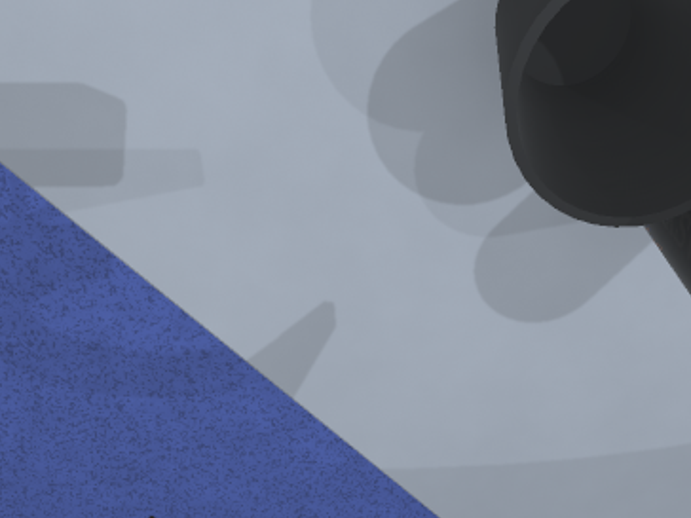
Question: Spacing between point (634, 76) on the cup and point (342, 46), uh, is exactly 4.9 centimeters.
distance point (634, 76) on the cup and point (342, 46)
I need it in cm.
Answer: 4.9 centimeters

